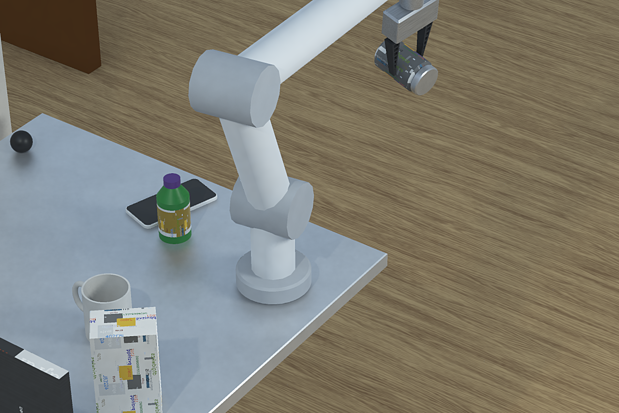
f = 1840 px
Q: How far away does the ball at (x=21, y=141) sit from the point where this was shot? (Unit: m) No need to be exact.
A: 3.5 m
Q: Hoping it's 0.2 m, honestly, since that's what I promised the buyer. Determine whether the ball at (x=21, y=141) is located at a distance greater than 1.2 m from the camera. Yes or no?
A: yes
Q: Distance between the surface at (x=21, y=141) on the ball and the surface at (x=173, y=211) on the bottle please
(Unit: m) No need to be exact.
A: 0.4 m
